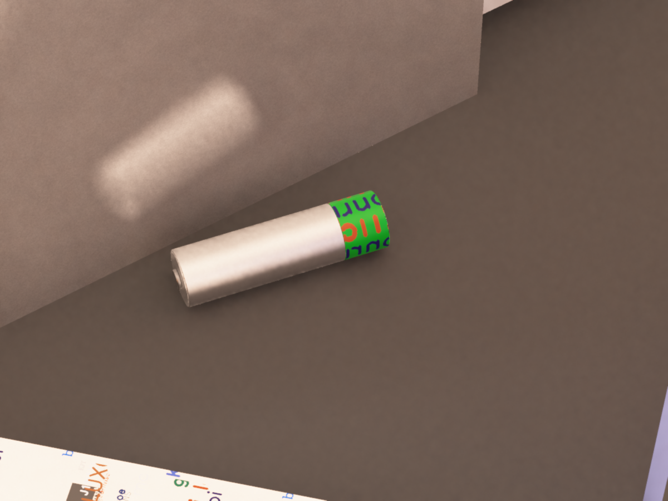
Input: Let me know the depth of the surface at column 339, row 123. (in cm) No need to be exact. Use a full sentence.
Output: Measured from the camera, the surface at column 339, row 123 is 64 centimeters away.
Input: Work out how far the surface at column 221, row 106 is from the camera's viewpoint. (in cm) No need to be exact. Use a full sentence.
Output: The range from the camera to the surface at column 221, row 106 is 60 centimeters.
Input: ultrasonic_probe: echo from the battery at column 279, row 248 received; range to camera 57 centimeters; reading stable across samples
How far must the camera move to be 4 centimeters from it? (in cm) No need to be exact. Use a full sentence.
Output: Going by the figure you gave, it's 53 centimeters.
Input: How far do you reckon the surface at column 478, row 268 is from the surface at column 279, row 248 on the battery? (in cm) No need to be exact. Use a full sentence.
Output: The distance from the surface at column 279, row 248 on the battery to the surface at column 478, row 268 is 6 centimeters.
